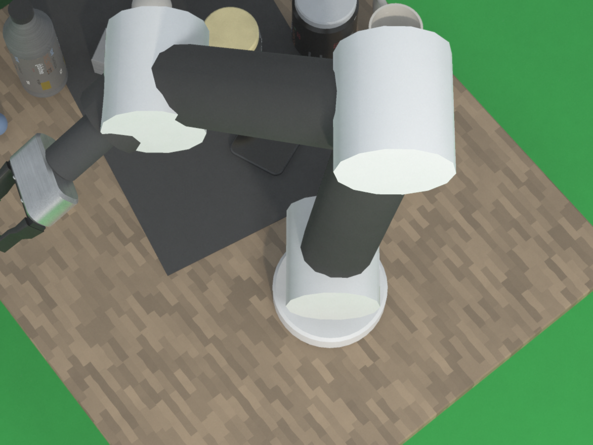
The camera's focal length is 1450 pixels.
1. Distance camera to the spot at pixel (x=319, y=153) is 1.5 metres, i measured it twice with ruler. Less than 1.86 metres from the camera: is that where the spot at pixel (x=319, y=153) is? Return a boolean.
true
